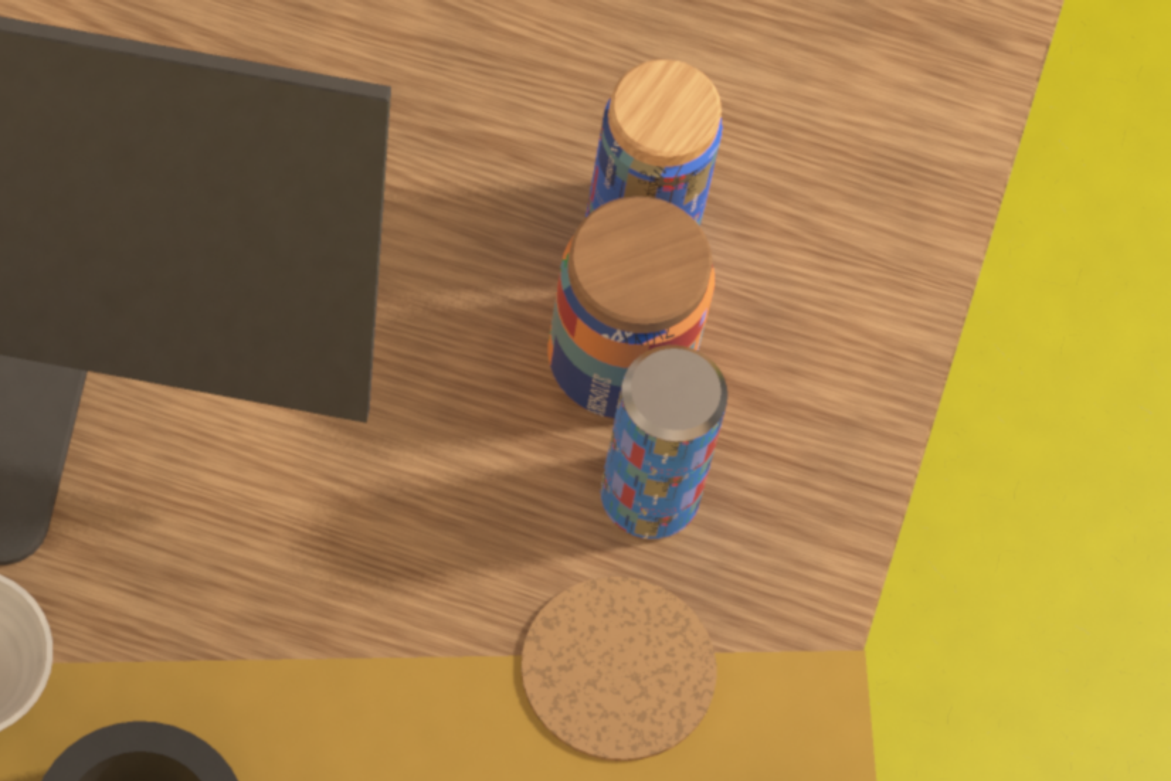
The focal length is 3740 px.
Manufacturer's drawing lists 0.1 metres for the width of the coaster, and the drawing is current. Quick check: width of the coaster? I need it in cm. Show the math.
Actual size = 10.0 cm, as given
No estimate is needed, so the answer is 10.0 cm.
